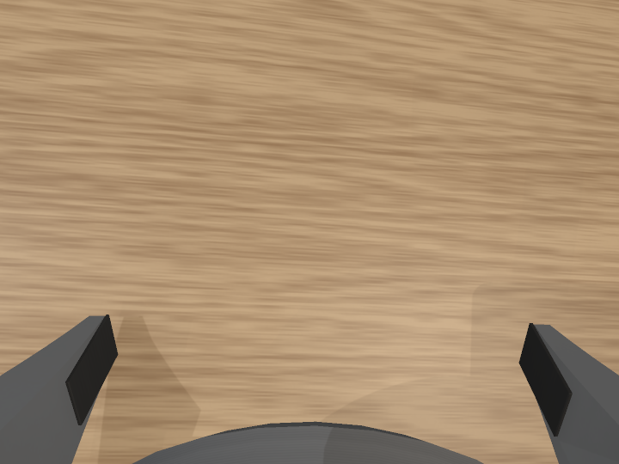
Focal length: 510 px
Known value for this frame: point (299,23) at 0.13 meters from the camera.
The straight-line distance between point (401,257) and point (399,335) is 0.019 meters.
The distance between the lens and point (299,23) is 0.13 meters.
